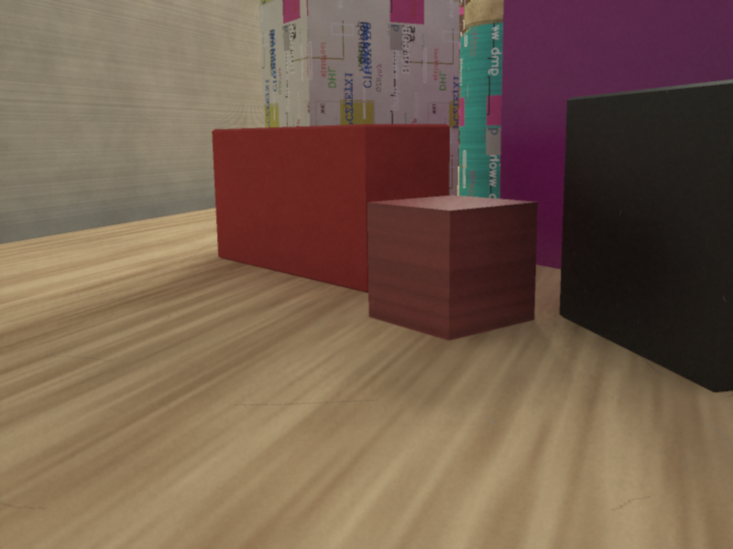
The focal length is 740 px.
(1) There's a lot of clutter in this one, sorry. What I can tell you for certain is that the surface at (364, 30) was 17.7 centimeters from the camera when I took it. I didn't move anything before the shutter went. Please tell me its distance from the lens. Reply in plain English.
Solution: The distance between the lens and the surface at (364, 30) is 17.7 centimeters.
